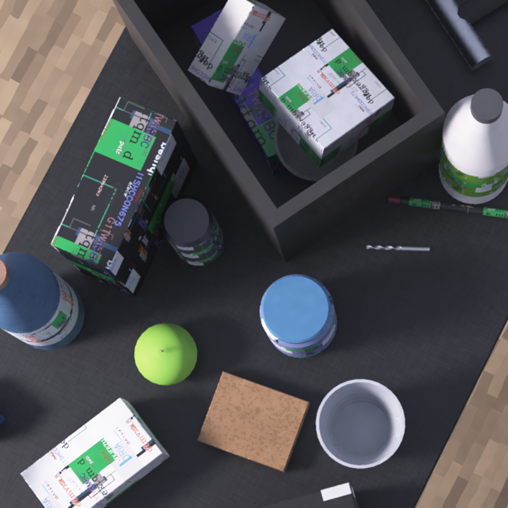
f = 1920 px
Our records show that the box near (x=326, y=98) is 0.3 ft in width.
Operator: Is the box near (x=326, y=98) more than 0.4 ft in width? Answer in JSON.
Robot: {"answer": false}
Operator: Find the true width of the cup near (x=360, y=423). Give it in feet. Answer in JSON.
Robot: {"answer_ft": 0.3}
